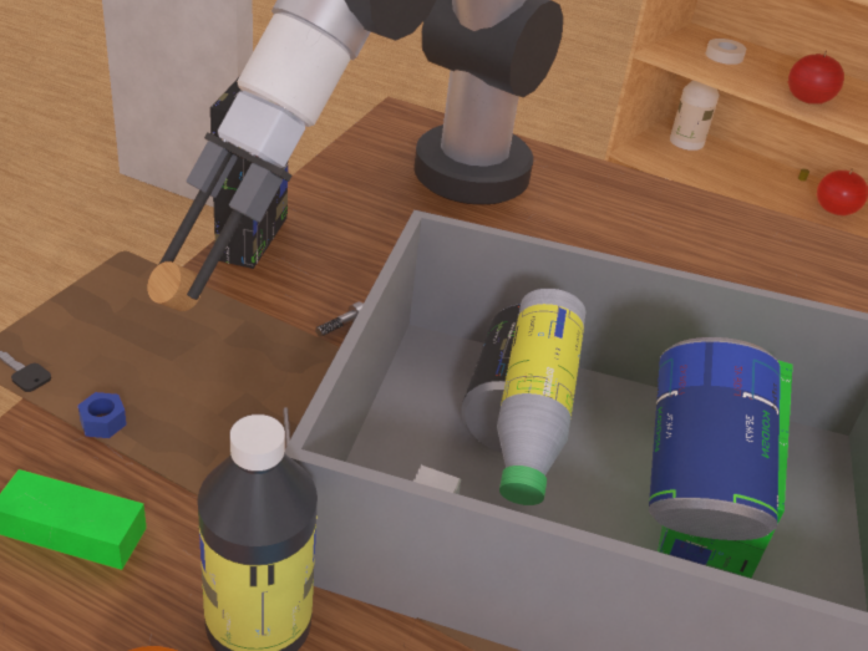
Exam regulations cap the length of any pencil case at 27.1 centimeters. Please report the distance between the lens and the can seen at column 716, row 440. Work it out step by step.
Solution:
True span ≈ 7.2 cm
Endpoints: (654, 437), (778, 439)
Apparent span = √((778 - 654)² + (439 - 437)²) = 124 px
Focal length ≈ 980 px
Depth = focal length × true span / apparent span = 980 × 7.2 / 124 = 56.9 cm
